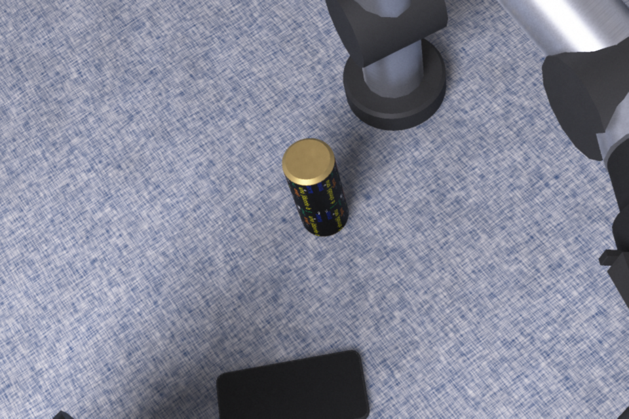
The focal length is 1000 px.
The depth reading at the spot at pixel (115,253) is 1126 mm.
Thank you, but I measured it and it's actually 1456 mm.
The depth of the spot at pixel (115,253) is 1456 mm.
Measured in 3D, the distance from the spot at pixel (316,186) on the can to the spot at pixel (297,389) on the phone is 273 mm.
